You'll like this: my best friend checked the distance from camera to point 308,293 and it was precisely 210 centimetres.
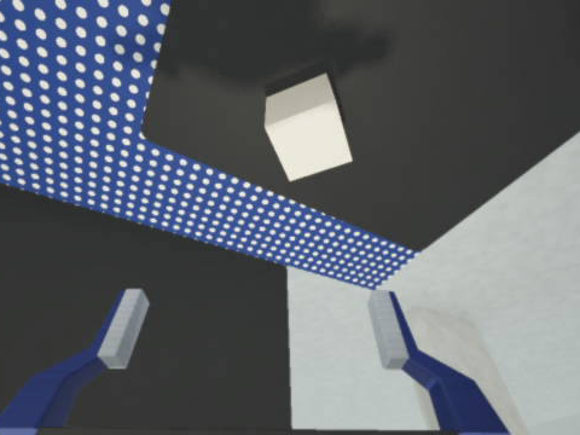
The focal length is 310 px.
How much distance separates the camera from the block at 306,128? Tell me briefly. The camera is 27.2 centimetres from the block at 306,128.
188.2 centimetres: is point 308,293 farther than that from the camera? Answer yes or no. yes
